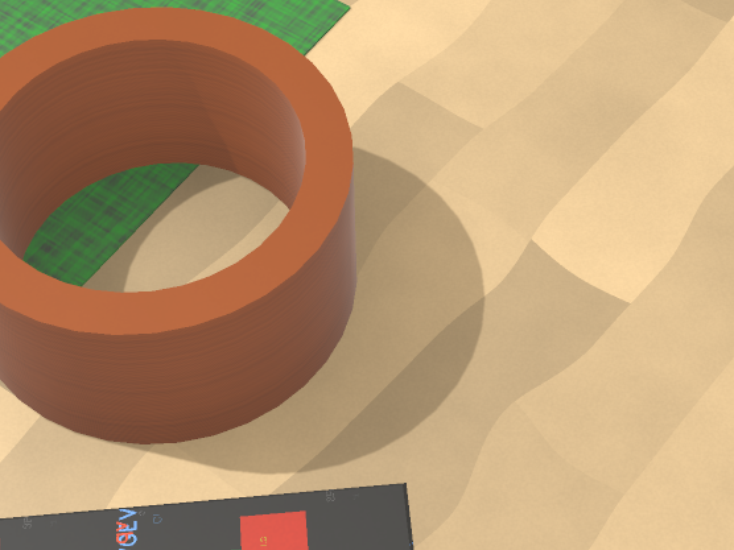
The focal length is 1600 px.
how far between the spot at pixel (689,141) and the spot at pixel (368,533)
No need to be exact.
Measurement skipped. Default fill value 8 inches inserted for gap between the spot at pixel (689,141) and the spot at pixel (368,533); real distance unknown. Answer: The distance from the spot at pixel (689,141) to the spot at pixel (368,533) is 7 inches.
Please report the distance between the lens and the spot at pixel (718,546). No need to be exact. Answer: The distance between the lens and the spot at pixel (718,546) is 15 inches.
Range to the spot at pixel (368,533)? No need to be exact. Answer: The camera is separated from the spot at pixel (368,533) by 12 inches.
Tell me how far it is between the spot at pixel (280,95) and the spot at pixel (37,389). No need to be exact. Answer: Straight-line distance, the spot at pixel (280,95) to the spot at pixel (37,389): 4 inches.
